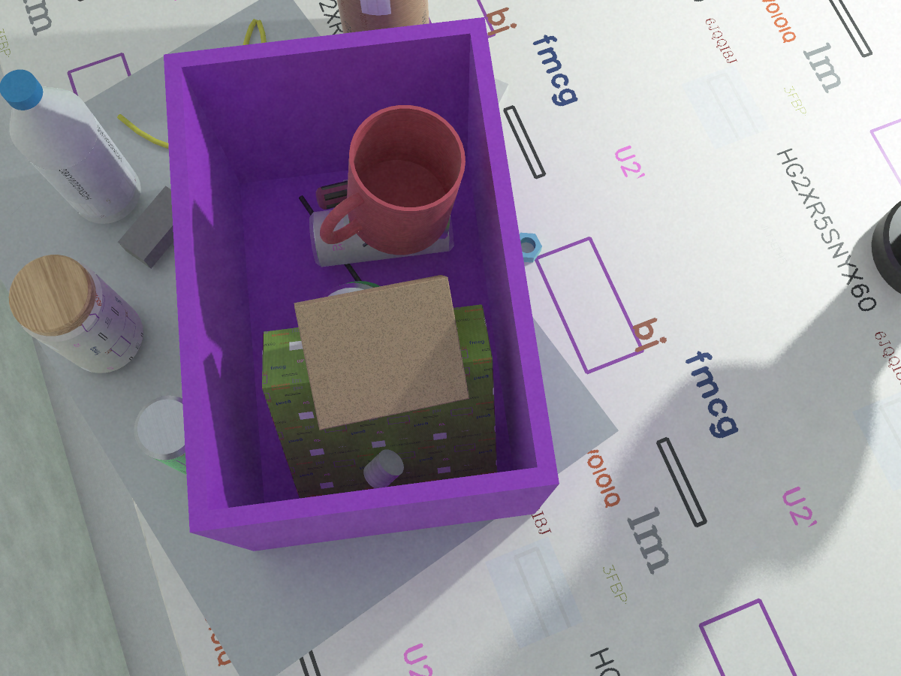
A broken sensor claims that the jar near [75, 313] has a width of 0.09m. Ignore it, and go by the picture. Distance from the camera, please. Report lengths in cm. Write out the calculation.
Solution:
Actual size ≈ 7.3 cm
Endpoints: (52, 349), (100, 278)
Apparent size = √((100 − 52)² + (349 − 278)²) = 86 px
Focal length ≈ 960 px
Distance = focal length × actual size ÷ apparent size = 960 × 7.3 ÷ 86 = 81.5 cm
